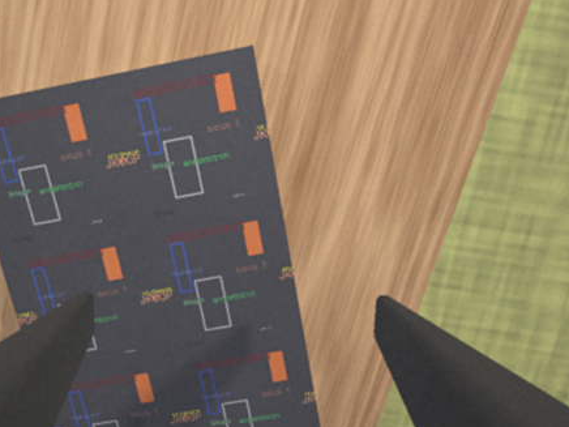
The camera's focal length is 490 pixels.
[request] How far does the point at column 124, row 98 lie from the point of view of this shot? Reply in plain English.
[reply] I'd estimate 0.192 m.
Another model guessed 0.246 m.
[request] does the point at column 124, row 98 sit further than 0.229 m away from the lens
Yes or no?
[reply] no
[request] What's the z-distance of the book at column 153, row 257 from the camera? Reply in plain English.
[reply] Looks like 0.213 m.
